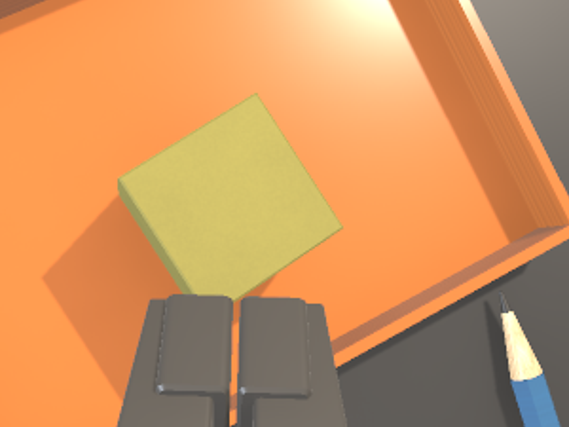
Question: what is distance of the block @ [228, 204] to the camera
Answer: Roughly 16.8 cm

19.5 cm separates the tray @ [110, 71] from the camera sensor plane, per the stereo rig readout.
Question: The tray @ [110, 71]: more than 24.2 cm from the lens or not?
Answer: No

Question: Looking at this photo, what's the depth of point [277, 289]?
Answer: Roughly 20 cm

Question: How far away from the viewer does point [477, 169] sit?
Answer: Roughly 21.4 cm

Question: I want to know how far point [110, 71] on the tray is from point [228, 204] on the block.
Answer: Roughly 5.7 cm

